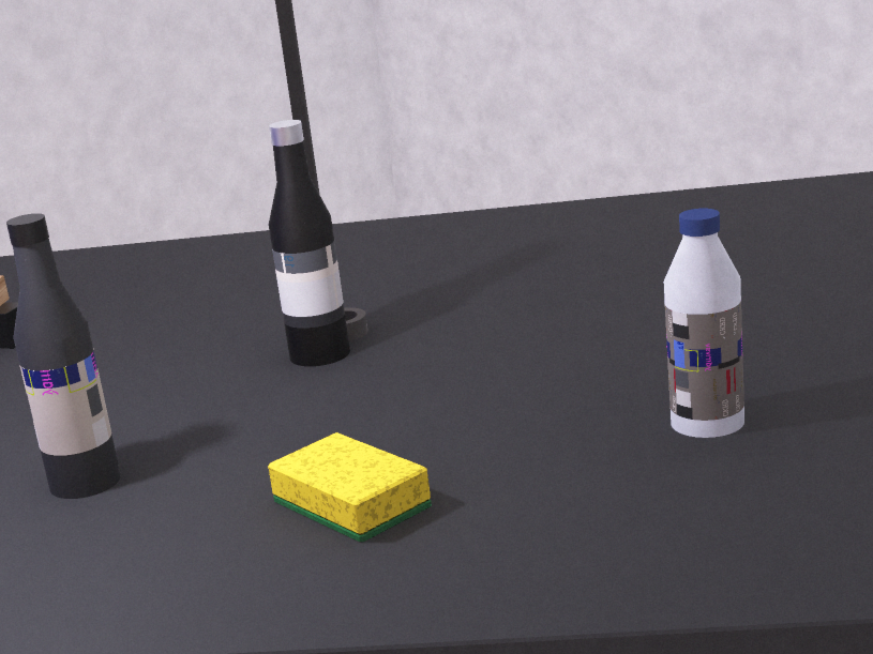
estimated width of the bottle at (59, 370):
5.9 centimetres
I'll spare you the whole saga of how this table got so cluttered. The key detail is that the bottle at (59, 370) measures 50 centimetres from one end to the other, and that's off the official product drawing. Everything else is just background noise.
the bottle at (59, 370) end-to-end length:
50 centimetres
